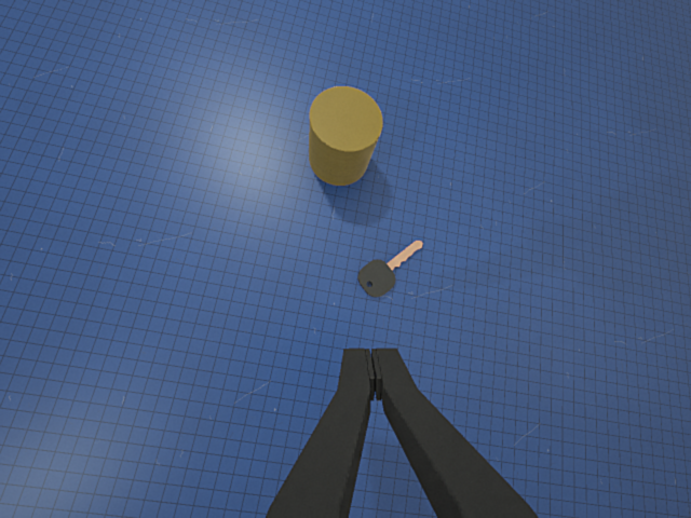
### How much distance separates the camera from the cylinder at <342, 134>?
6.4 inches.

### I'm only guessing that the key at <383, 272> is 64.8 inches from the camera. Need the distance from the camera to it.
7.5 inches.

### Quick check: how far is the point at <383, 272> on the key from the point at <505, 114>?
6.7 inches.

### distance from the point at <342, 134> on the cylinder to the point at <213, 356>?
5.9 inches.

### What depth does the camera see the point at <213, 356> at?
6.7 inches.

